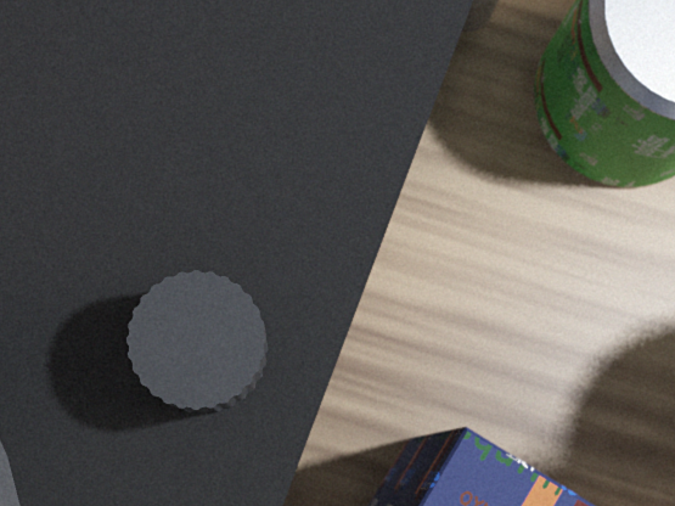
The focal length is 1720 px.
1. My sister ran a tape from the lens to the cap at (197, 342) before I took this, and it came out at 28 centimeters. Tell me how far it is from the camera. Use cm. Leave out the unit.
28
